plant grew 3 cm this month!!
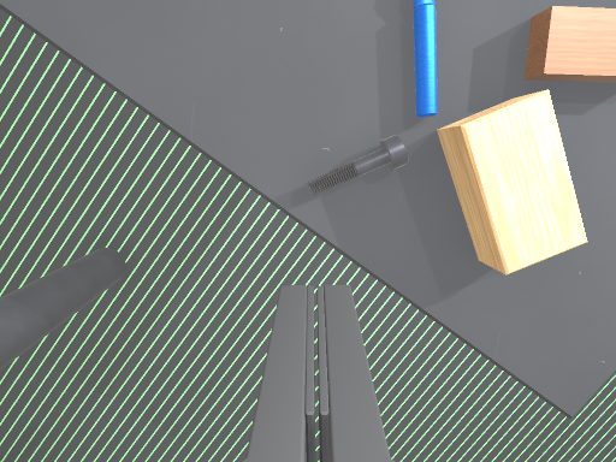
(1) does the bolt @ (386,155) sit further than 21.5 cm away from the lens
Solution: no
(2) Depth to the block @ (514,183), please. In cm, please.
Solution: 17 cm
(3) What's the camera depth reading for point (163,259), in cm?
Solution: 92.9 cm
